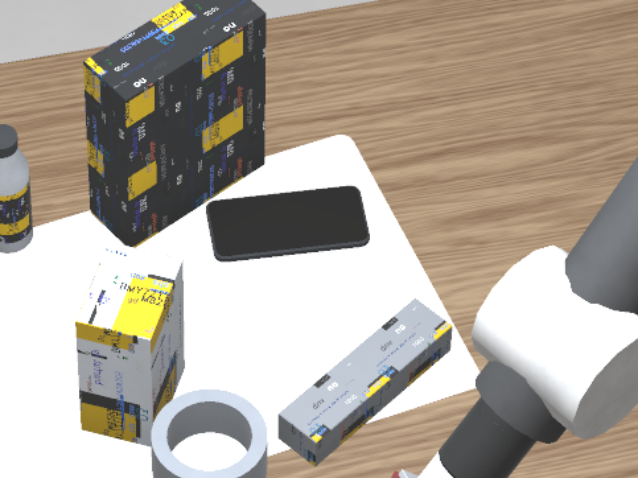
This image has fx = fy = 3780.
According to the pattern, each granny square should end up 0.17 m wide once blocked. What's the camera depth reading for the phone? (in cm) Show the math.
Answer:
True size ≈ 14.6 cm
Edge pixels: (211, 232), (364, 215)
Apparent size = √((364 - 211)² + (232 - 215)²) = 154 px
Distance = focal length · true size / apparent size = 3780 · 14.6 / 154 = 358.4 cm
